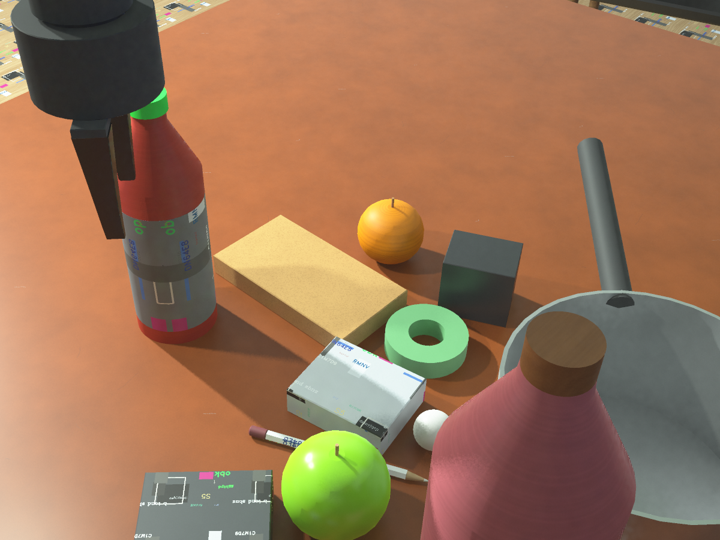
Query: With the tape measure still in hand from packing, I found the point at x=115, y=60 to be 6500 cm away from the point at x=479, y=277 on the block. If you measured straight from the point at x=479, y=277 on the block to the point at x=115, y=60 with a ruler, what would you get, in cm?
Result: I think there's been a mix-up: it looks like 39.1 cm, not 6500 cm.
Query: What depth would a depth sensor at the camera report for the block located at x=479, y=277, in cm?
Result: 75 cm
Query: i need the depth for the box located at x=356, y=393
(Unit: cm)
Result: 67.8 cm
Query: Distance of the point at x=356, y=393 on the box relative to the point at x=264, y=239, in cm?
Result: 21.5 cm
